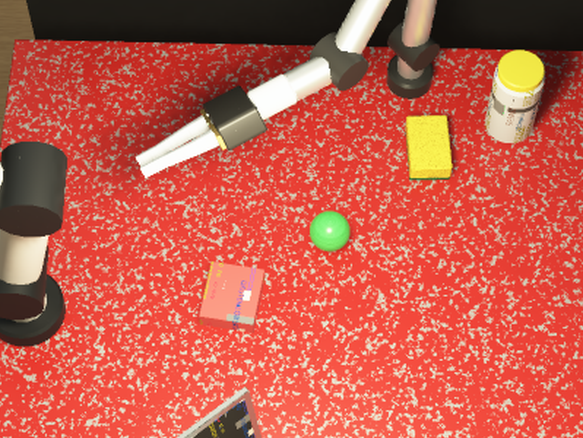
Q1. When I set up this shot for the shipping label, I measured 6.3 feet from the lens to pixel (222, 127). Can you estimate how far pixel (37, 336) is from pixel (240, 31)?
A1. 2.4 feet.

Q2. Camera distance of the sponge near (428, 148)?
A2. 7.3 feet.

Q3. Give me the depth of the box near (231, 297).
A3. 7 feet.

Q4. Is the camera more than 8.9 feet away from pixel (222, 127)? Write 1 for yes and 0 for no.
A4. 0

